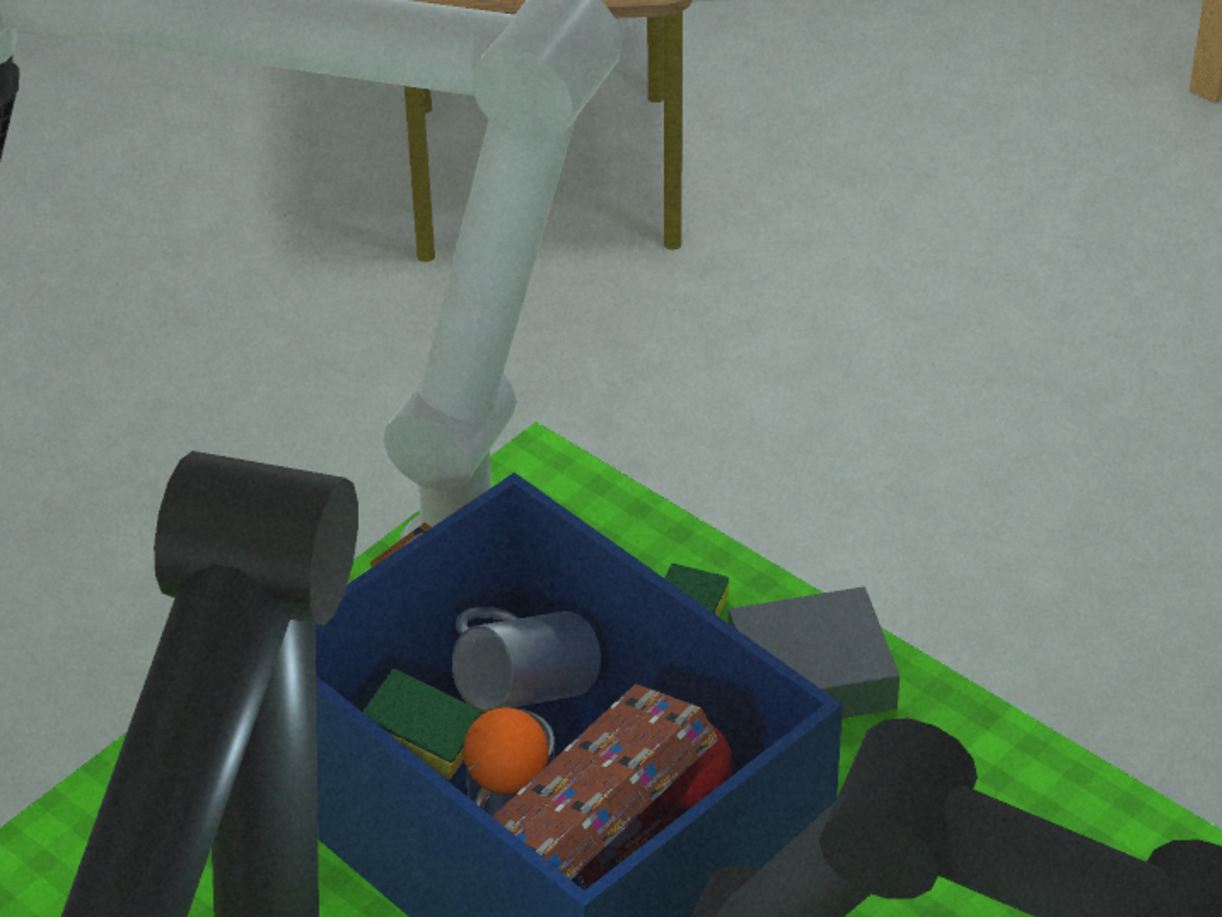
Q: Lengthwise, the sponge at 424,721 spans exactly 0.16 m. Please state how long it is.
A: The span of the sponge at 424,721 along its longest direction is 0.16 m.
